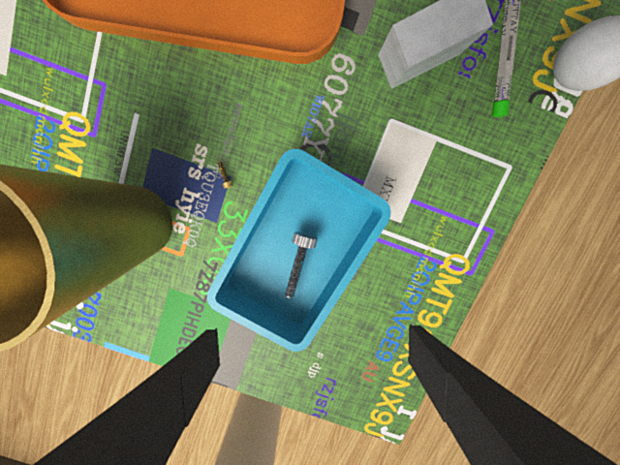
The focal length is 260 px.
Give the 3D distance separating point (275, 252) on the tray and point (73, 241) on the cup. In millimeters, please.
about 125 millimeters
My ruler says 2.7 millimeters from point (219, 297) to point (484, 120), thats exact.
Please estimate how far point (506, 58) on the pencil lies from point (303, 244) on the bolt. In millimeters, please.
about 190 millimeters
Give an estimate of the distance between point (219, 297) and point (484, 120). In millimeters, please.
That 2.7 millimeters doesn't fit this picture. I'd estimate 238 millimeters.
